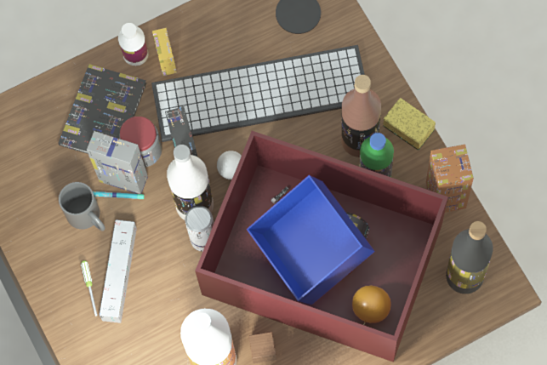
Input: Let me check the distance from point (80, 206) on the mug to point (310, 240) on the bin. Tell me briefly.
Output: About 48 cm.
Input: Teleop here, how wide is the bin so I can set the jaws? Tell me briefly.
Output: Somewhere near 18 cm.
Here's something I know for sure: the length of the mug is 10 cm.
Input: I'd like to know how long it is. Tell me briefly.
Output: It's 10 cm.
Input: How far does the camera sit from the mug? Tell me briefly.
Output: Depth: 339 cm.
